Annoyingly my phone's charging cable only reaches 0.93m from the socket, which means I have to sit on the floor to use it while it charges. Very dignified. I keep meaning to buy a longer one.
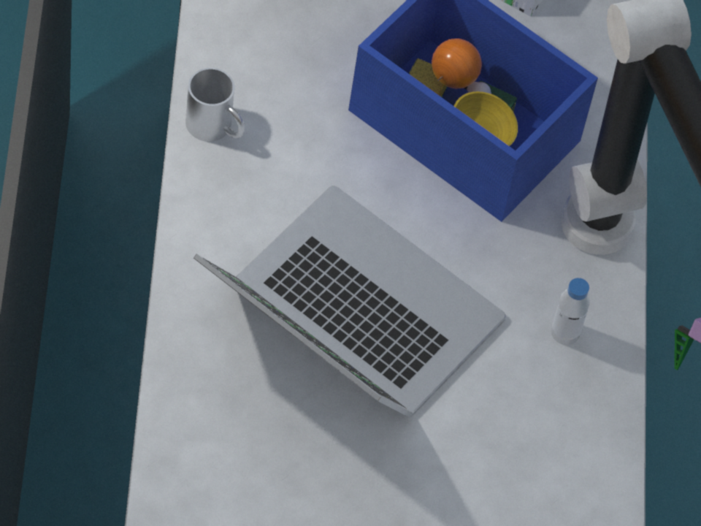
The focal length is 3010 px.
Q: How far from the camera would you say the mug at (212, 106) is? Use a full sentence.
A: The camera depth at the mug at (212, 106) is 4.49m.
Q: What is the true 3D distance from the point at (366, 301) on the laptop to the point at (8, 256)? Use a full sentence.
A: The straight-line distance between the point at (366, 301) on the laptop and the point at (8, 256) is 0.58m.
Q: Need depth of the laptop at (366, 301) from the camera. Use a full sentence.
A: In camera coordinates, the laptop at (366, 301) has a depth of 4.44m.
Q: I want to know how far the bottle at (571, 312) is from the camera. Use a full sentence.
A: The camera depth at the bottle at (571, 312) is 4.36m.
